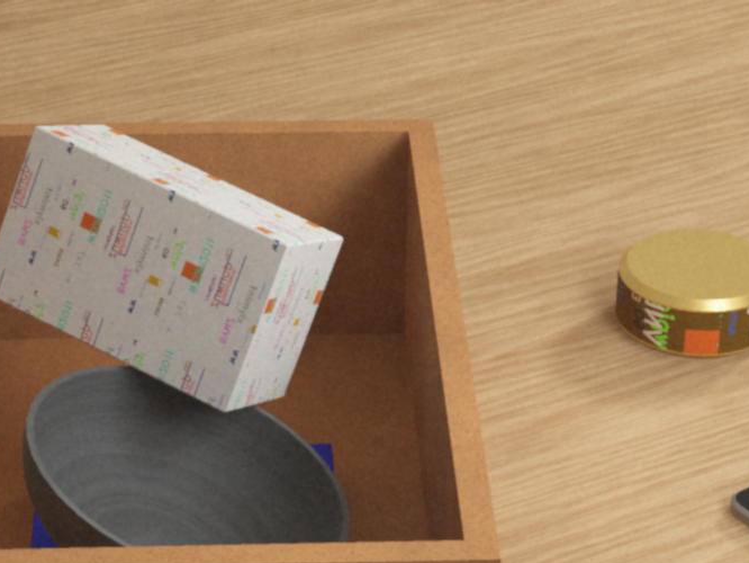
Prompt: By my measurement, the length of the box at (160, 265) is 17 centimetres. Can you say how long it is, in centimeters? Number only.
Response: 17

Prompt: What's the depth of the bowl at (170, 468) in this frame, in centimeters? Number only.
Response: 135.8

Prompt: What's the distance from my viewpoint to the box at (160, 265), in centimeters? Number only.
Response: 131.7

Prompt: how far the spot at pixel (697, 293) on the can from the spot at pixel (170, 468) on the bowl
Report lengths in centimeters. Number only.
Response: 37.7

